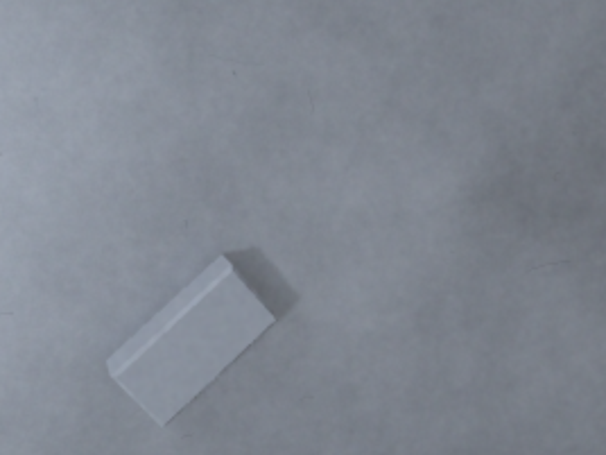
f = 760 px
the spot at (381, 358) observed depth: 0.295m.
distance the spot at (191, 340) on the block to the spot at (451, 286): 0.107m.
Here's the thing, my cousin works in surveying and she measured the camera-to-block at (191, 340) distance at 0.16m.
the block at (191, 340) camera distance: 0.16m.
